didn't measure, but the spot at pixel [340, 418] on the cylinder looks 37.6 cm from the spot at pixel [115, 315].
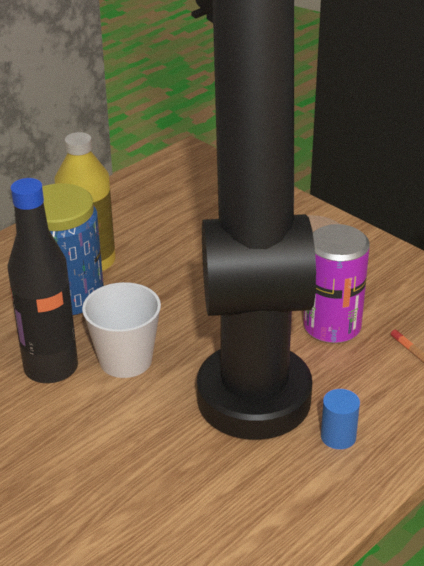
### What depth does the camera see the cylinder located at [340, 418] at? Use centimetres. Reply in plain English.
Around 103.4 cm.

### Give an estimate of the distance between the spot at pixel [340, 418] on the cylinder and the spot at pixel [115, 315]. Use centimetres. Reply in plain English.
Just about 28.5 cm.

